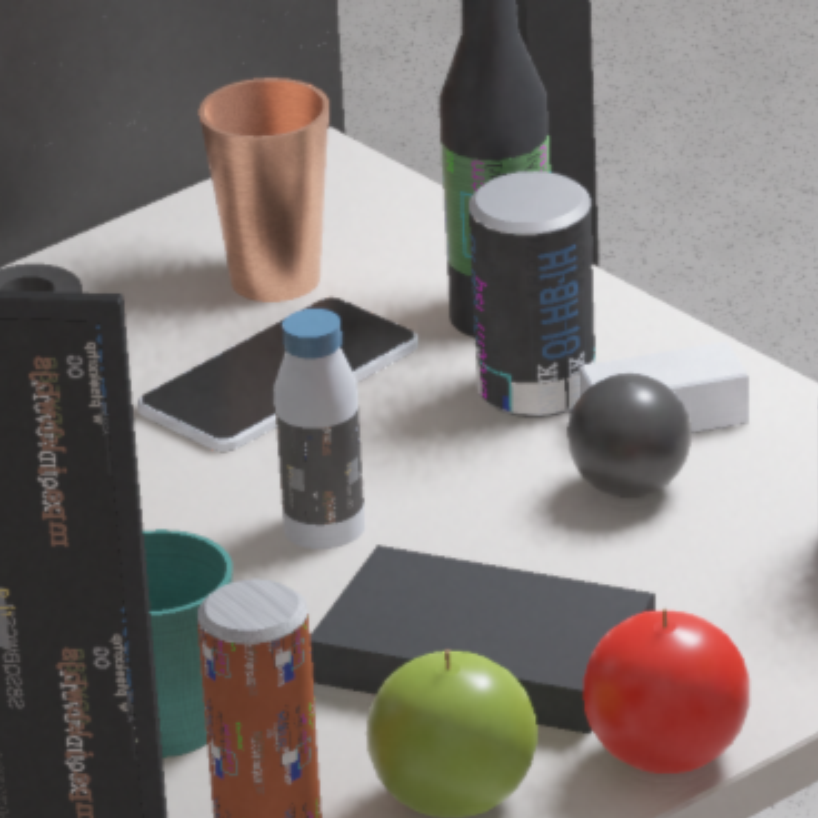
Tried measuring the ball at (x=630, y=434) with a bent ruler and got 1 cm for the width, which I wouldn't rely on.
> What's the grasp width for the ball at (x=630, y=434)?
6 cm.
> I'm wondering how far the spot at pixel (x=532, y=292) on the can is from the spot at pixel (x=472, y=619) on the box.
25 cm.
